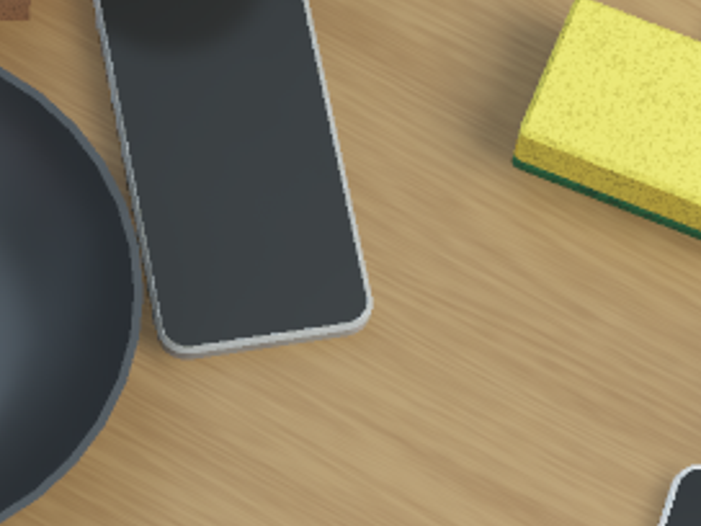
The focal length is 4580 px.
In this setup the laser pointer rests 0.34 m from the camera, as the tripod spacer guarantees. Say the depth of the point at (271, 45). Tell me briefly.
Somewhere near 1.57 m.
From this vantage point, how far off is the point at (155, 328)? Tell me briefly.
1.53 m.
